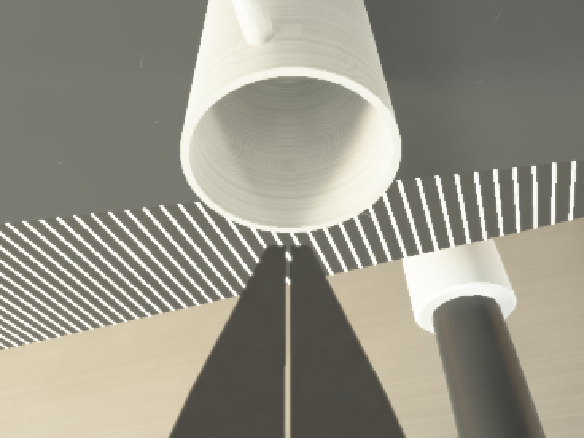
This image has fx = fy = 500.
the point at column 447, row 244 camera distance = 41.4 cm
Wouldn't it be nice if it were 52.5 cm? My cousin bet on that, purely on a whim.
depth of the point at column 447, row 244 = 41.4 cm
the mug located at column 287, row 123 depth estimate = 26 cm
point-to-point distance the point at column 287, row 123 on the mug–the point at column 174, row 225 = 16.4 cm
